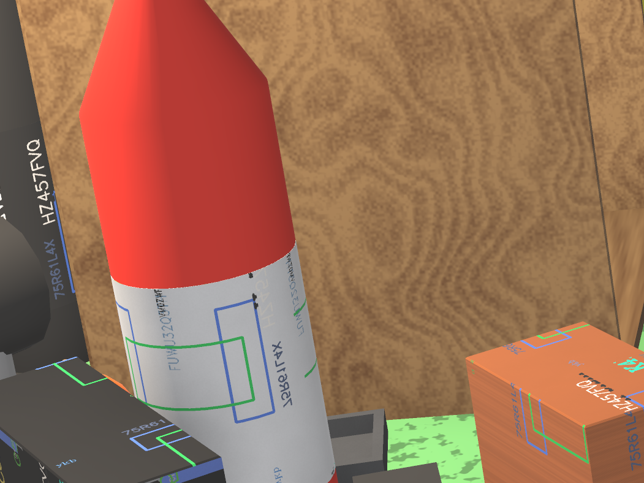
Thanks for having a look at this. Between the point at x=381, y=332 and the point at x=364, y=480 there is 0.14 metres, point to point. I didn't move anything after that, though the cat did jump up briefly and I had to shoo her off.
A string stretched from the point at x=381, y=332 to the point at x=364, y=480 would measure 0.14 metres.
